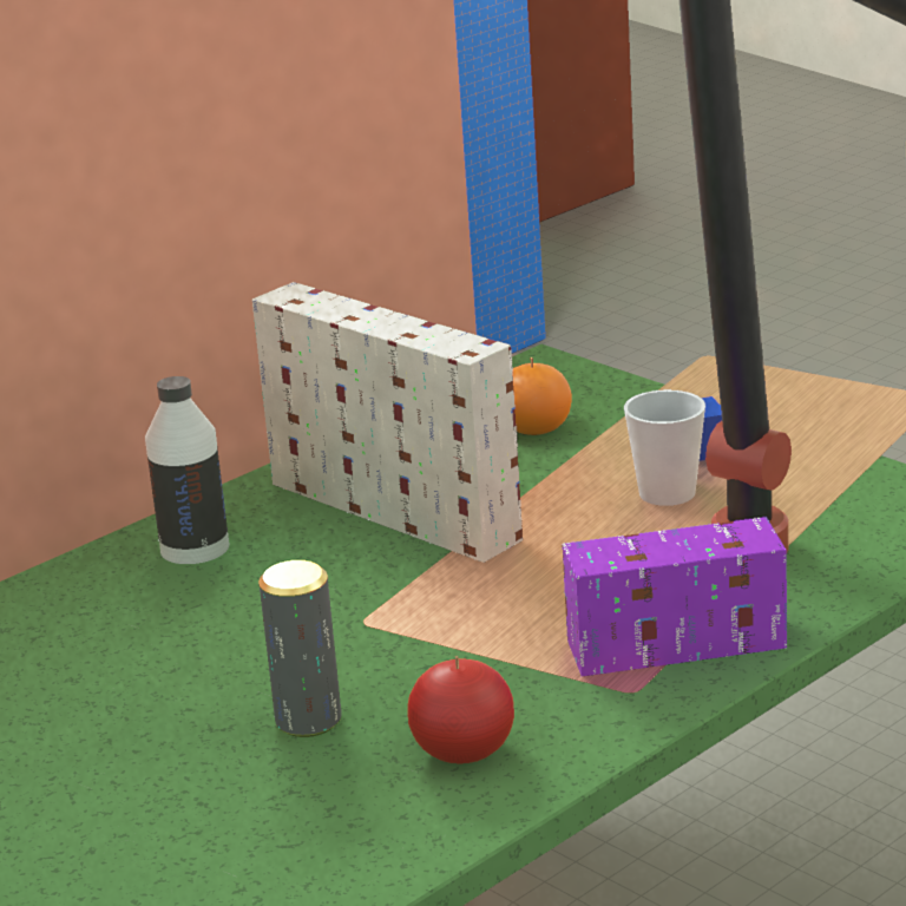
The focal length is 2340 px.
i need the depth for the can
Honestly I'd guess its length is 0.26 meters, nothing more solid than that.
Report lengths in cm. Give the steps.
Physical span ≈ 14.0 cm
Edge pixels: (291, 562), (311, 735)
Span in the image = √((311 - 291)² + (735 - 562)²) = 174 px
Distance from the camera = focal length × physical span / span in the image = 2340 × 14.0 / 174 = 188.3 cm
